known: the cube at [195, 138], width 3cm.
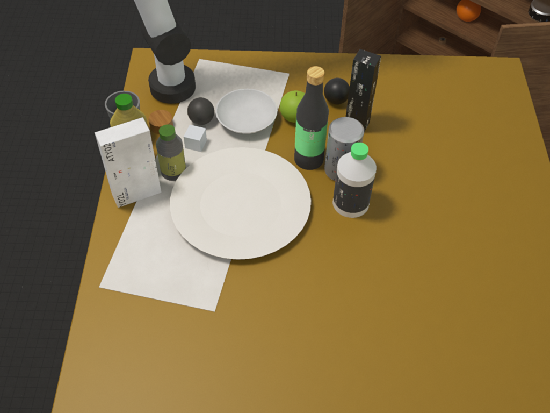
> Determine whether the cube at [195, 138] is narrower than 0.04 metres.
Yes
